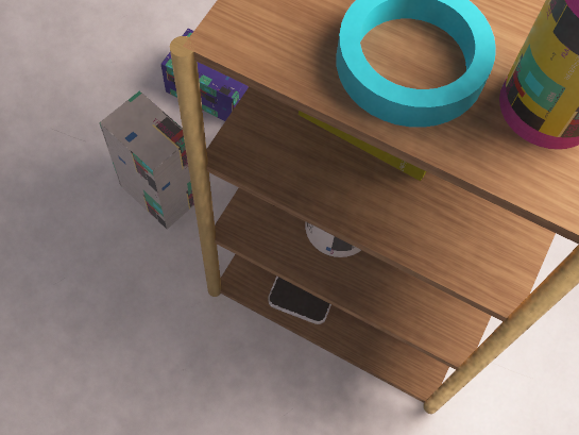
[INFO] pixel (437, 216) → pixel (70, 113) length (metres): 0.619
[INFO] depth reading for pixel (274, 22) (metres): 0.54
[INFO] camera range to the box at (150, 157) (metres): 0.873
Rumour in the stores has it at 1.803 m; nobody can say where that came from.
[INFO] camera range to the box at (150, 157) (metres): 0.873
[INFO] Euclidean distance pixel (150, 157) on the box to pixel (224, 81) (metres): 0.209
